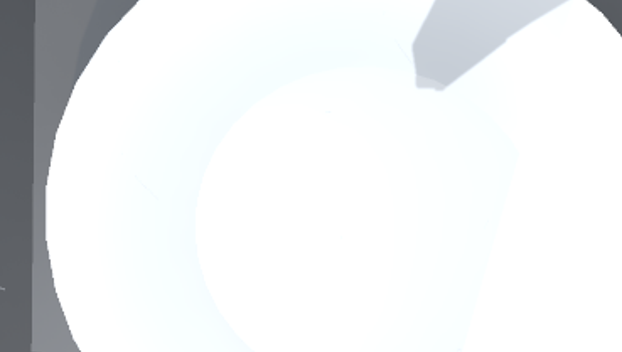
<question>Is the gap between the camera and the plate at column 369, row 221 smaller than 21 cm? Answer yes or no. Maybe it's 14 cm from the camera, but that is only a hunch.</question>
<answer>no</answer>
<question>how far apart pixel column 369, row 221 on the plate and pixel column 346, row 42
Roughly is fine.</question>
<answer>6 cm</answer>
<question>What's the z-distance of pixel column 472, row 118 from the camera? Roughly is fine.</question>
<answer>24 cm</answer>
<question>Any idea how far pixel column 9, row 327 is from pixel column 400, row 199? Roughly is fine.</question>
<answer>15 cm</answer>
